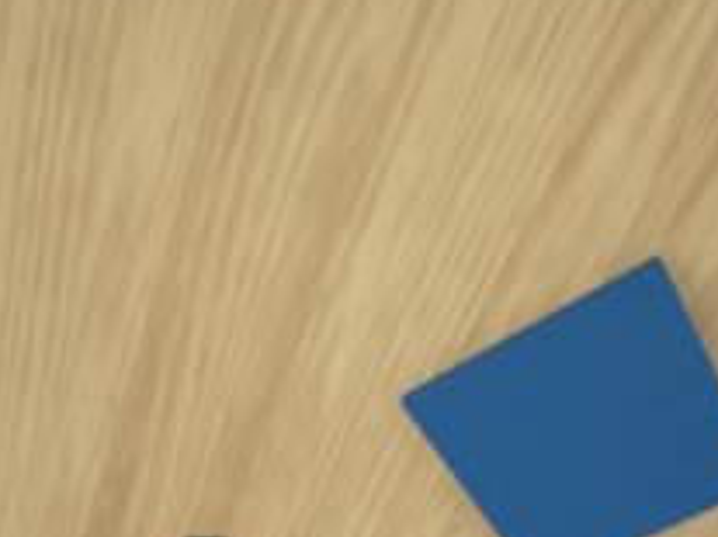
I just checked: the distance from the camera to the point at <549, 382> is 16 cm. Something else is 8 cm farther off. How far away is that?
24 cm.
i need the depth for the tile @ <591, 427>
~16.2 cm.
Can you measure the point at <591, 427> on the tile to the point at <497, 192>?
~6.2 cm.
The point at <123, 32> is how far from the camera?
~15.8 cm.
